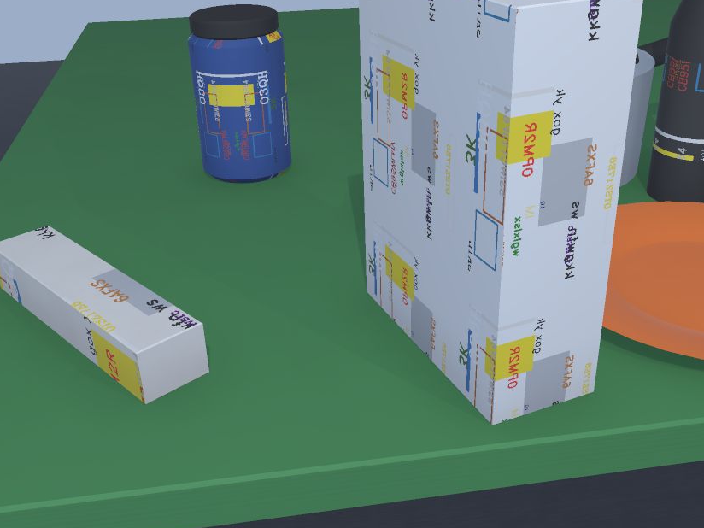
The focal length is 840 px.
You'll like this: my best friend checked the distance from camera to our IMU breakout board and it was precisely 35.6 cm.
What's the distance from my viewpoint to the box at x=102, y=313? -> 48.1 cm
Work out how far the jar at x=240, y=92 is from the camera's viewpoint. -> 69.3 cm
